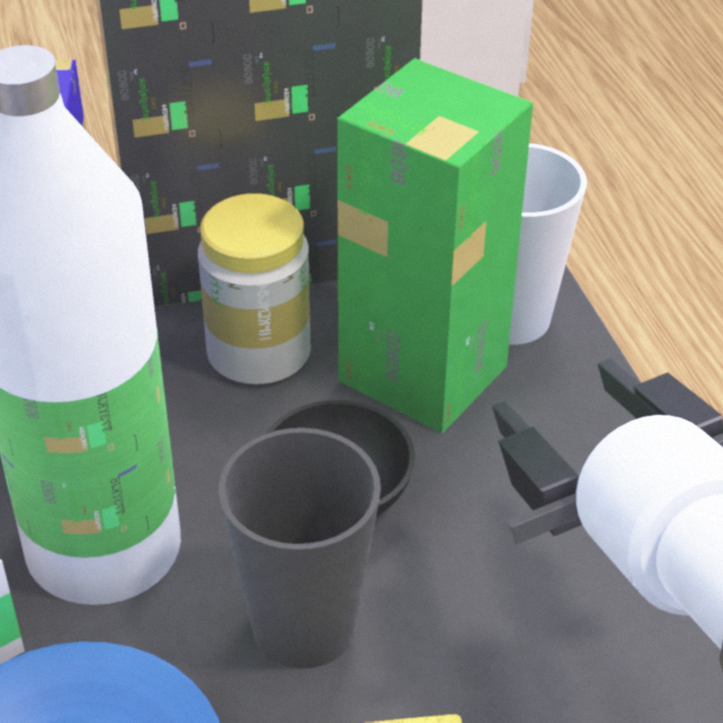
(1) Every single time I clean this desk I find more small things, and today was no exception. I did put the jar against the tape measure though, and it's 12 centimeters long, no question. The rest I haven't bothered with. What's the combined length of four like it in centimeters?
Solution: 48 centimeters
